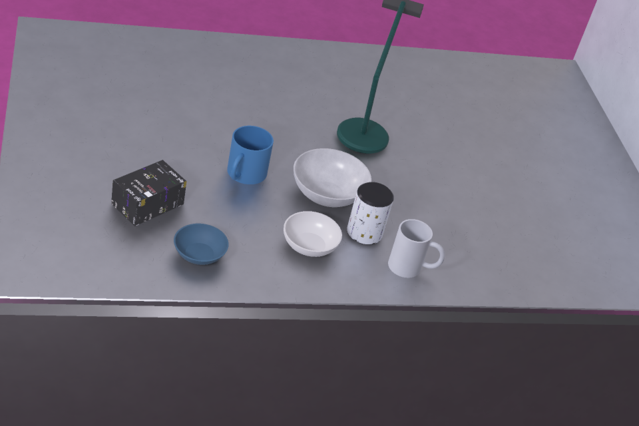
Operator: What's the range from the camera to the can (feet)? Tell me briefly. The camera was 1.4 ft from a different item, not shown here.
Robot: Somewhere near 6.7 ft.
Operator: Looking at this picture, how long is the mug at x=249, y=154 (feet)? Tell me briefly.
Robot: About 0.4 ft.
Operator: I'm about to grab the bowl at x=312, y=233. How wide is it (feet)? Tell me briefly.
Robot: Somewhere near 0.4 ft.
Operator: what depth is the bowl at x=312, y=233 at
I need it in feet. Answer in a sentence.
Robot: That's 6.8 ft.
